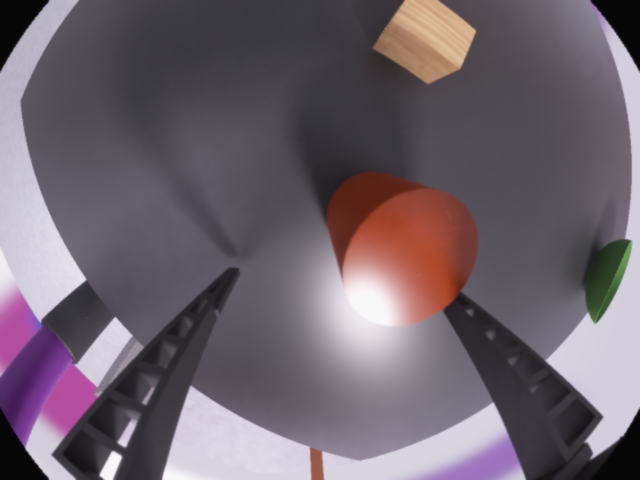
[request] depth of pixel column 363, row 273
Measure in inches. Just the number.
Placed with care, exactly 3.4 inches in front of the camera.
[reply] 3.4
